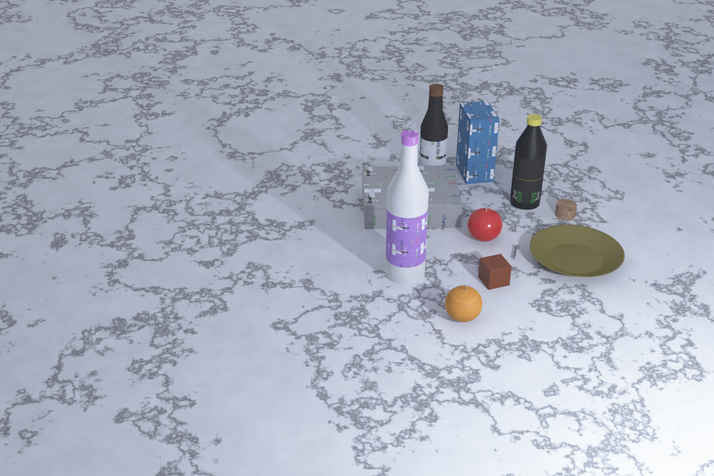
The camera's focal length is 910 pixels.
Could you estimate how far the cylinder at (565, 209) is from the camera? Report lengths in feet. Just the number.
6.2
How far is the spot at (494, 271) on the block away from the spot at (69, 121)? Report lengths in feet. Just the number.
4
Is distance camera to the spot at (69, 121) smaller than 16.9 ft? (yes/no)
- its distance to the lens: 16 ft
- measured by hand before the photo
yes
